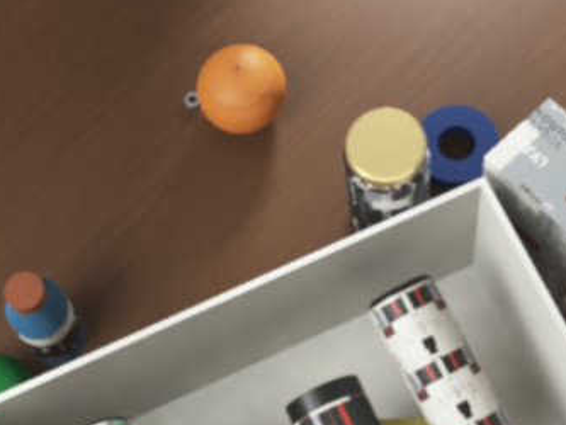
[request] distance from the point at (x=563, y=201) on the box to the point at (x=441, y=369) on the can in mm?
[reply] The straight-line distance between the point at (x=563, y=201) on the box and the point at (x=441, y=369) on the can is 148 millimeters.
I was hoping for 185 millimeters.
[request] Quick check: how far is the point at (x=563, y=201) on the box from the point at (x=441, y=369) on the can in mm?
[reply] As the crow flies, the point at (x=563, y=201) on the box to the point at (x=441, y=369) on the can is 148 millimeters.
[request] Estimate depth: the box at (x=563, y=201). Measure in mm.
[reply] The distance from the camera to the box at (x=563, y=201) is 1057 millimeters.
